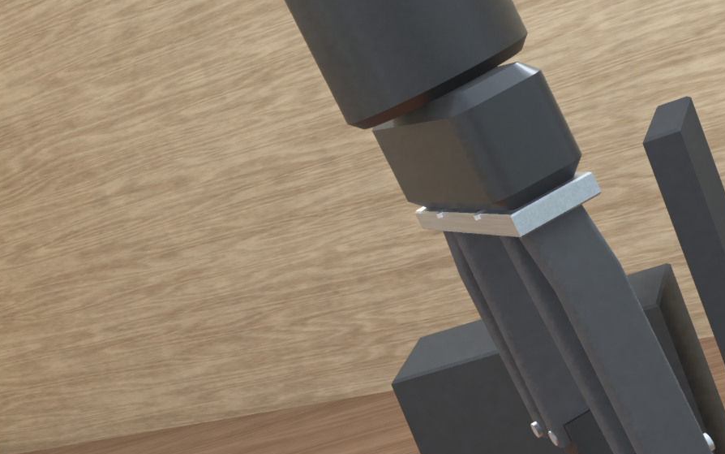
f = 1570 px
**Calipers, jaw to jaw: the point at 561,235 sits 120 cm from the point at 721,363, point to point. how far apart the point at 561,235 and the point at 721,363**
The segment joining the point at 561,235 and the point at 721,363 has a length of 120 cm.

